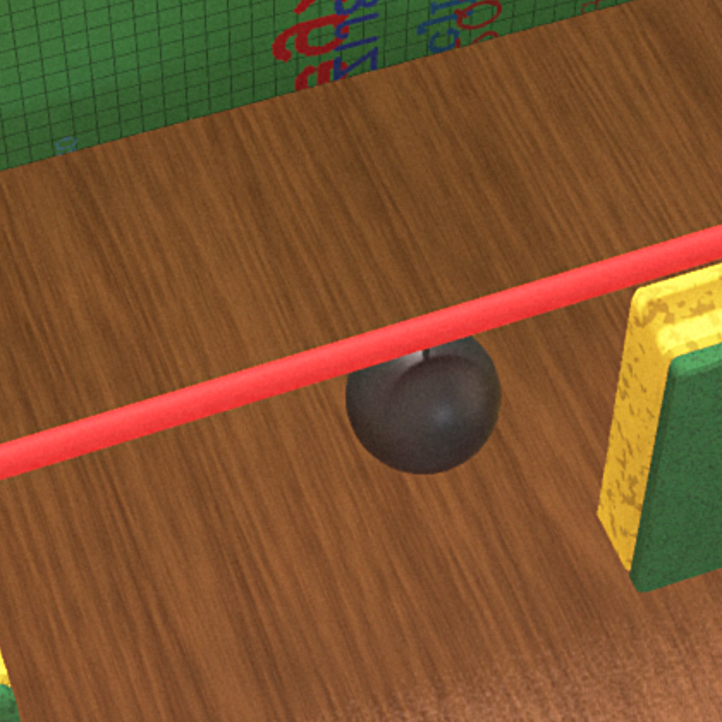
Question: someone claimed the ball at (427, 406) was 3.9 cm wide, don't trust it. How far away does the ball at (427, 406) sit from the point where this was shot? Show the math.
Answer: Real size ≈ 3.3 cm
Edge pixels: (357, 434), (499, 390)
Size in pixels = √((499 − 357)² + (434 − 390)²) = 149 px
Focal length ≈ 2470 px
Depth = focal length × real size / size in pixels = 2470 × 3.3 / 149 = 54.7 cm
